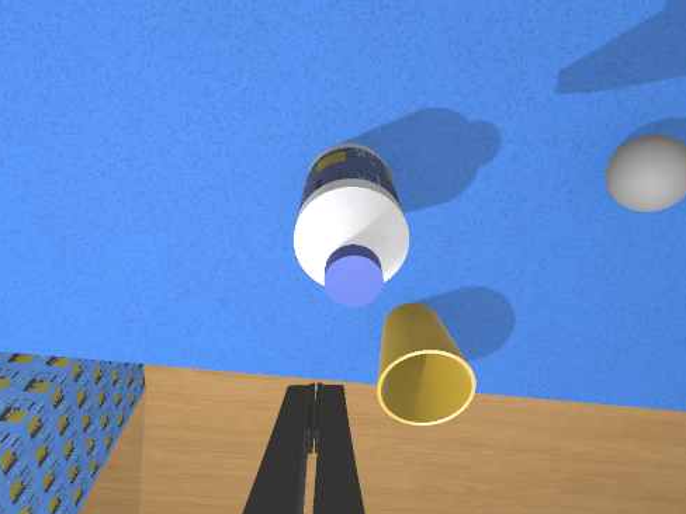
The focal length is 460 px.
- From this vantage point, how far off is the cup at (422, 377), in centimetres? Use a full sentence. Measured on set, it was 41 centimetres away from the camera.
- Along the camera's viewing axis, the cup at (422, 377) is 41 centimetres out.
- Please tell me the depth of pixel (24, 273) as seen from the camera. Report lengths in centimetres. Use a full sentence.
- Pixel (24, 273) has a depth from the camera of 40 centimetres.
